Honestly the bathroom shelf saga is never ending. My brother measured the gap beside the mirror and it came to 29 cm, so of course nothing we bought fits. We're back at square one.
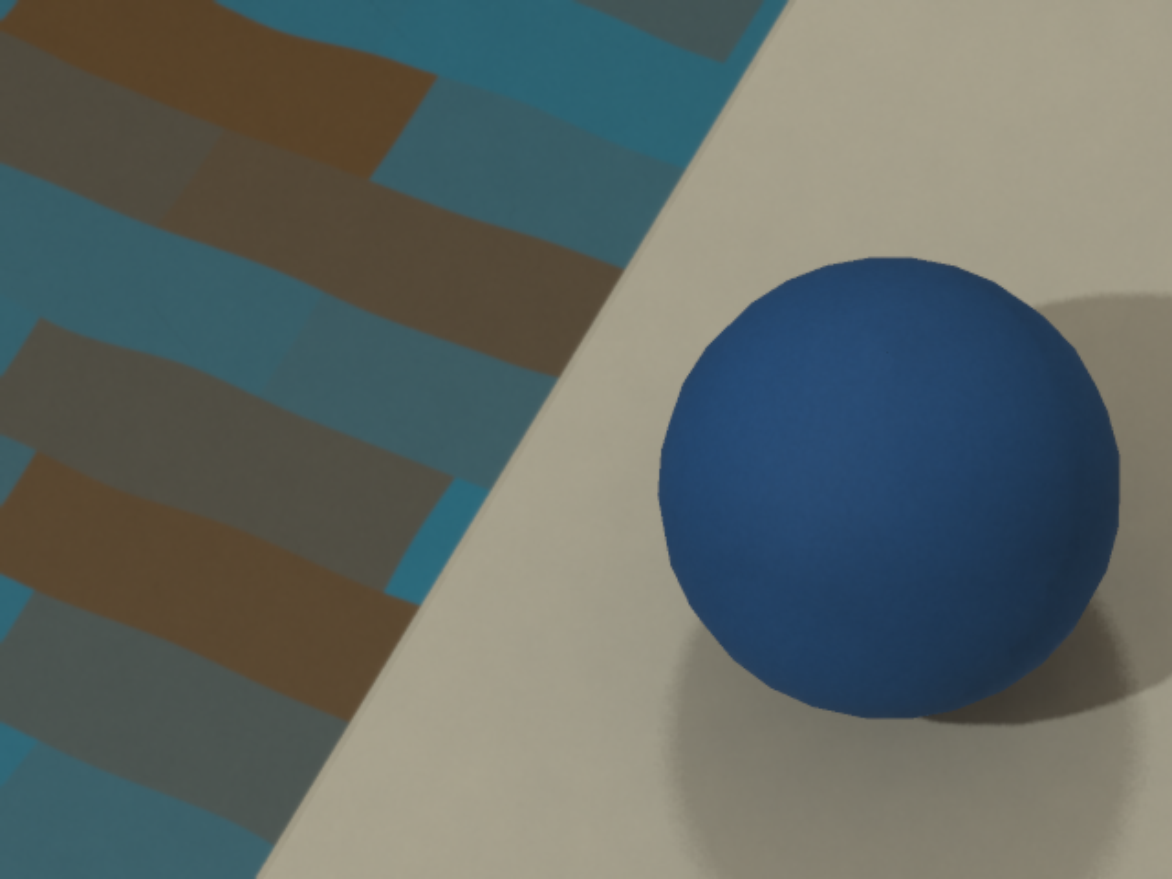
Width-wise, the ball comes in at 6.5 cm.
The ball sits 50.3 cm from the camera.
